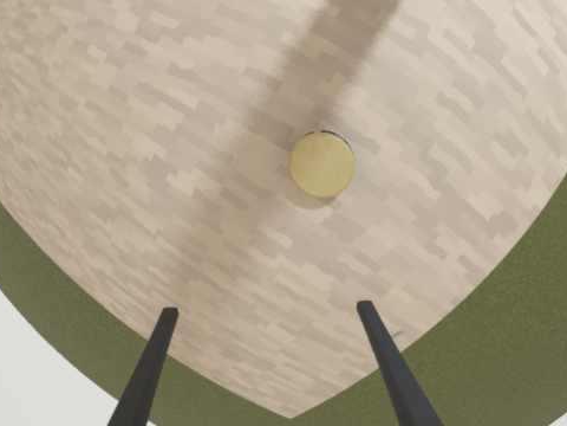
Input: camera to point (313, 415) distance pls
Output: 200 centimetres
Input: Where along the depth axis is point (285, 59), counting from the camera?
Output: 33 centimetres
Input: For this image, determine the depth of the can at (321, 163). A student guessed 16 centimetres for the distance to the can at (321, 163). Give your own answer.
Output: 34 centimetres
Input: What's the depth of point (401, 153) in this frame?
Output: 35 centimetres
